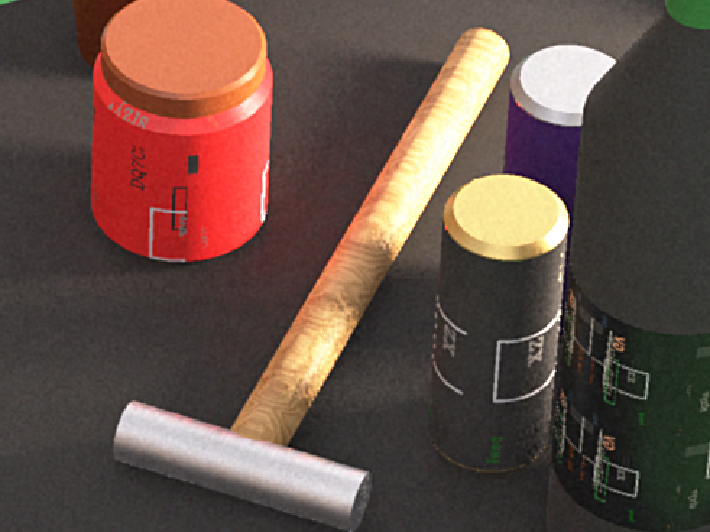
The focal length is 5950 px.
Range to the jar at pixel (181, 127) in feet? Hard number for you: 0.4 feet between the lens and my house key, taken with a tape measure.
8.6 feet.
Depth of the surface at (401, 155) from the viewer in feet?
8.9 feet.
